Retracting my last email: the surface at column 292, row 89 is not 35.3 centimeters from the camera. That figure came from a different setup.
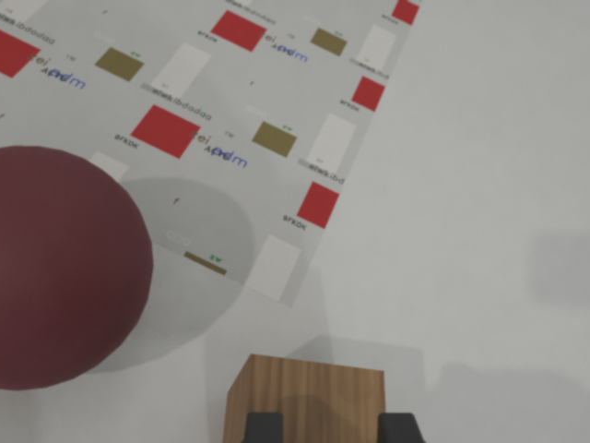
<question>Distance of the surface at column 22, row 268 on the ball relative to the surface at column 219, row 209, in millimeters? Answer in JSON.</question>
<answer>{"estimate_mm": 103}</answer>
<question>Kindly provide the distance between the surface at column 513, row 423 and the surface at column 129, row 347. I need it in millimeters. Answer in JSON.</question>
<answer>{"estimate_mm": 140}</answer>
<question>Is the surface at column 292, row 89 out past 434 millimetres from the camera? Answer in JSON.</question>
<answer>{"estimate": false}</answer>
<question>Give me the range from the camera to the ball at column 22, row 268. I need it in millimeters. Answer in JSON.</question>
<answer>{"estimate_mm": 132}</answer>
